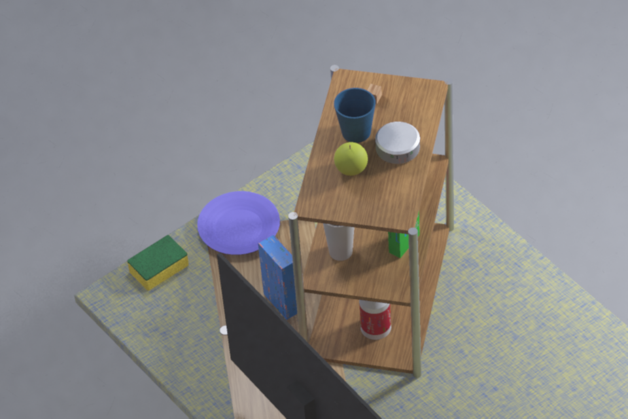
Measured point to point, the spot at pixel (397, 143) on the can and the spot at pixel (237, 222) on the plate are 0.6 m apart.
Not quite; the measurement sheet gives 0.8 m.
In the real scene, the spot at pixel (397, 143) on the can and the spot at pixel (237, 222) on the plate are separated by 0.8 m, point to point.
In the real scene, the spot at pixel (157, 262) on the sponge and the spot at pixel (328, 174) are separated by 0.7 m, point to point.
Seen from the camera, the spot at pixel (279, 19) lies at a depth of 7.8 m.
